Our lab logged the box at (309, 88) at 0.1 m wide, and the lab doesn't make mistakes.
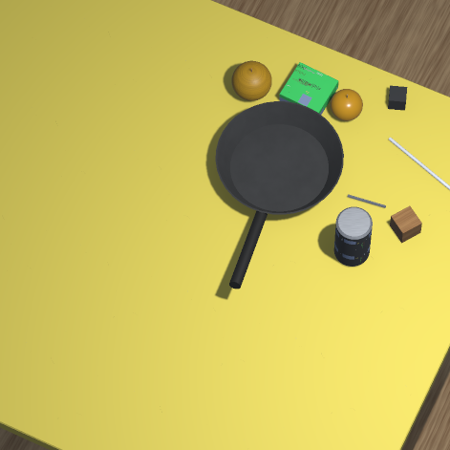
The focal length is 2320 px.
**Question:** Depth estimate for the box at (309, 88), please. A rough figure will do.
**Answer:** 4.9 m

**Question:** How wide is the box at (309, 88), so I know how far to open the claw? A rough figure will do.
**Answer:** 0.1 m

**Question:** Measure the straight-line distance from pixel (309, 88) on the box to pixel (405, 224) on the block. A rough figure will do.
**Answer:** 0.4 m

